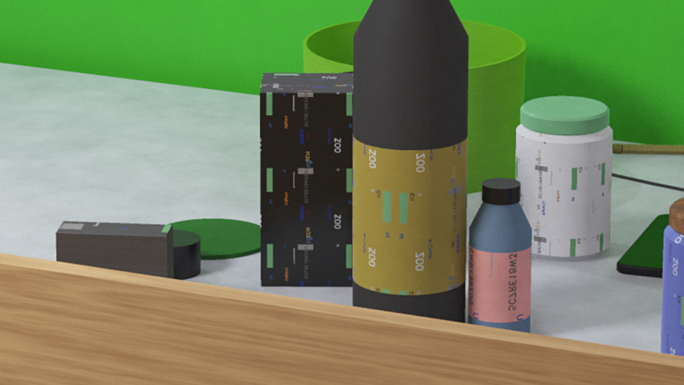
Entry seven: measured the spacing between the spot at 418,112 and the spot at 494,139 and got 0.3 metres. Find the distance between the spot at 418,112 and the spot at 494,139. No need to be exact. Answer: 0.3 metres.
